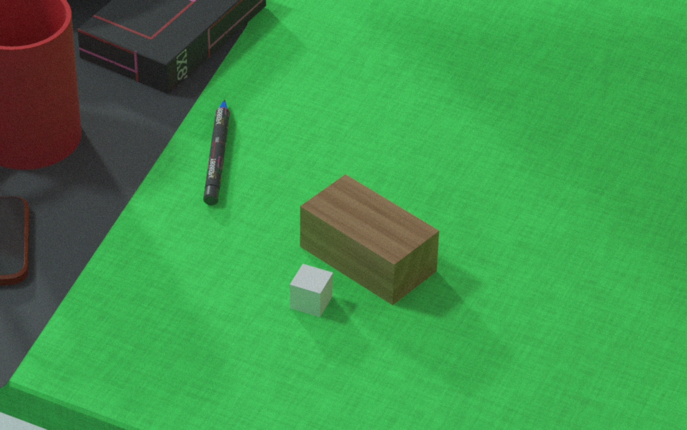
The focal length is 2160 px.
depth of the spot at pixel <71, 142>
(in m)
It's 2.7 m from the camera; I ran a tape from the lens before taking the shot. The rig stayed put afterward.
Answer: 2.7
